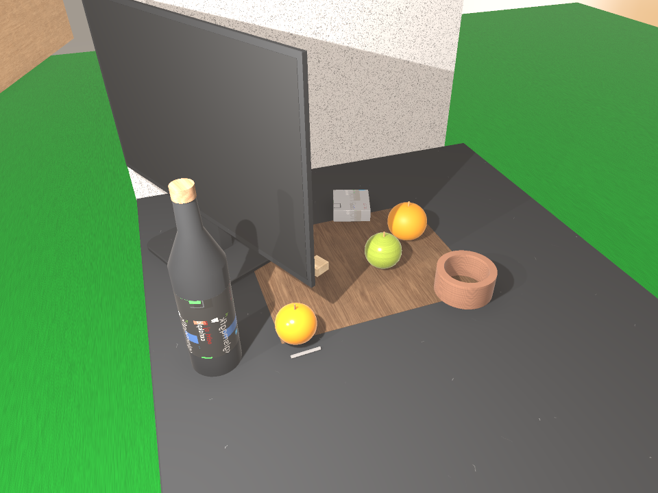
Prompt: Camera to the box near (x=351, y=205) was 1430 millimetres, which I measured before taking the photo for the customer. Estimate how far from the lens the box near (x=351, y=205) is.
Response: 1430 millimetres

